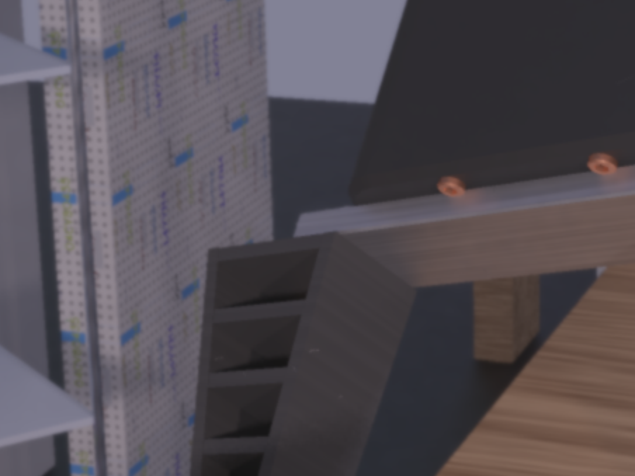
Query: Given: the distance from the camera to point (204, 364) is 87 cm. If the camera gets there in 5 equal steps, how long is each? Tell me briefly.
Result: That comes to 17.4 cm.
